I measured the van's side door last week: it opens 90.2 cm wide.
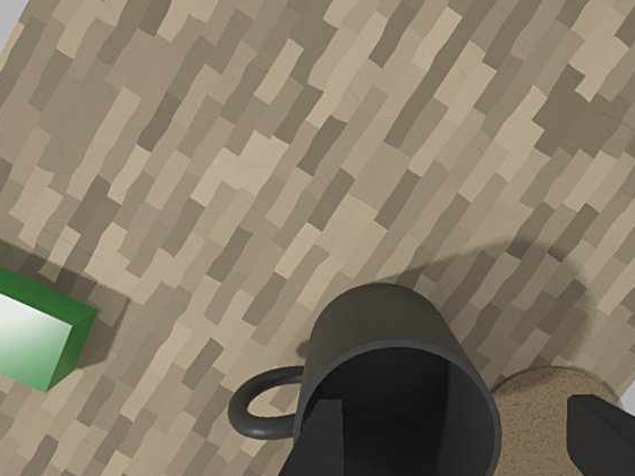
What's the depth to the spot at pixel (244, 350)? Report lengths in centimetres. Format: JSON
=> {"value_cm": 29.9}
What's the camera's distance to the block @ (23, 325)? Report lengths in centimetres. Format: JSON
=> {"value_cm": 27.3}
